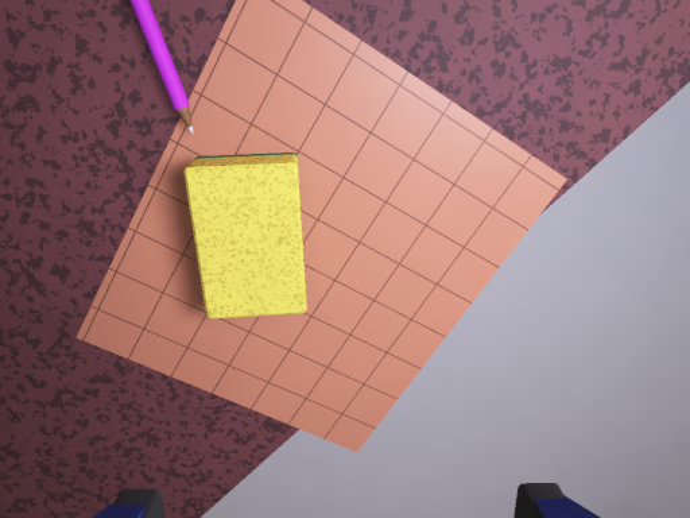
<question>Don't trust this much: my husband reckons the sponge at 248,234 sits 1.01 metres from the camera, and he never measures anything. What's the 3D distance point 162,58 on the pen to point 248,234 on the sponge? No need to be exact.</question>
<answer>0.12 metres</answer>
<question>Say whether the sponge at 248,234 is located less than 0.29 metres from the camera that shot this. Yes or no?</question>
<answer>No</answer>
